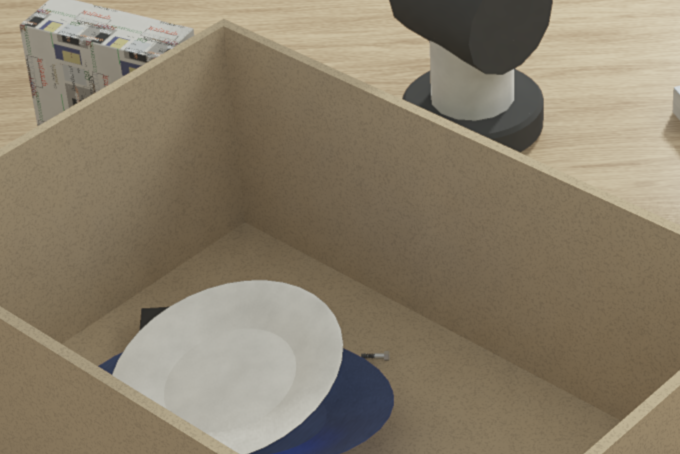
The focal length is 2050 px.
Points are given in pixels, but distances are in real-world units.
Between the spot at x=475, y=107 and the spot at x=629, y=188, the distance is 0.17 m.
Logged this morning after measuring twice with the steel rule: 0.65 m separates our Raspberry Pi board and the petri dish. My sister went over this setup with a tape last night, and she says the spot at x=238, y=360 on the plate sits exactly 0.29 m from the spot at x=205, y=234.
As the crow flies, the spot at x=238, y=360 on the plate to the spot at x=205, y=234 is 0.29 m.
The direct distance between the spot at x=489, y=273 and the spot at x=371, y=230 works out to 0.14 m.
